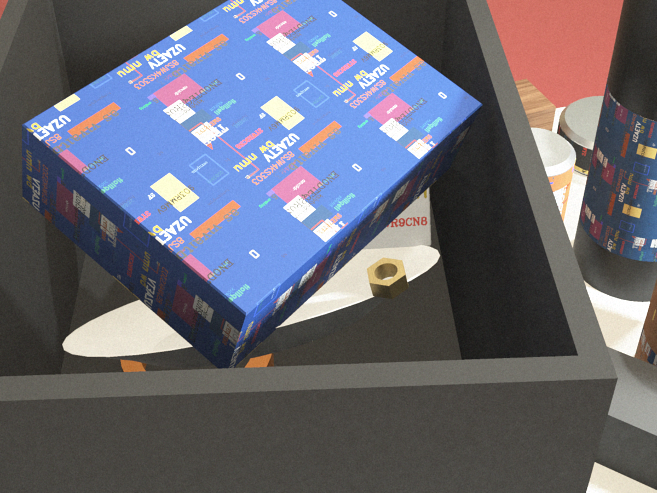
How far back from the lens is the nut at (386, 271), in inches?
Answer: 20.9in.
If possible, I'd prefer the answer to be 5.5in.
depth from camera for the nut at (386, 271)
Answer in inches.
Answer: 20.9in.
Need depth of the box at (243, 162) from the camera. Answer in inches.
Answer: 19.3in.
